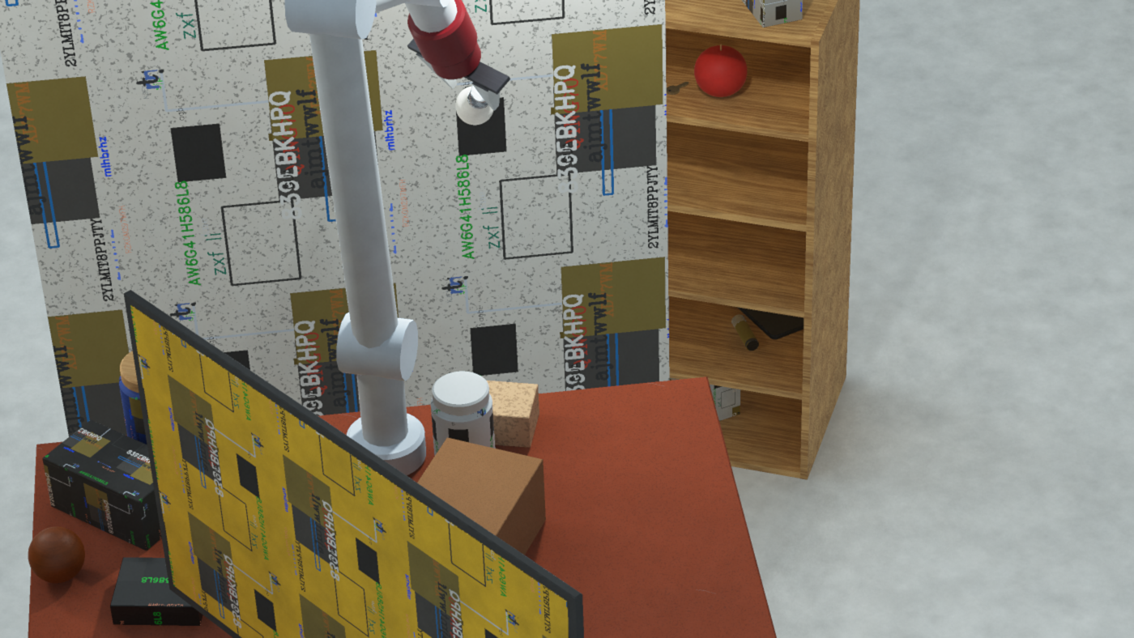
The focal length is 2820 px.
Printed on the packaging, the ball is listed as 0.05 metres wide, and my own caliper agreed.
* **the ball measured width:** 0.05 metres
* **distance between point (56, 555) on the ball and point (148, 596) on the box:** 0.09 metres
